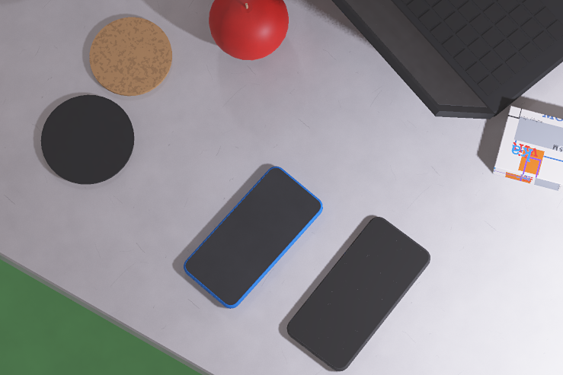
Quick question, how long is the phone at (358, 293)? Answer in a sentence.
The overall length of the phone at (358, 293) works out to 0.5 feet.
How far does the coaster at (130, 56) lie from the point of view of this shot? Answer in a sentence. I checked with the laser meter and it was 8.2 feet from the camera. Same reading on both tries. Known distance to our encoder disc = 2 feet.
The z-distance from the camera to the coaster at (130, 56) is 8.2 feet.
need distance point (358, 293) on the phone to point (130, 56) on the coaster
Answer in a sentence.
The vector from point (358, 293) on the phone to point (130, 56) on the coaster has a length of 1.1 feet.
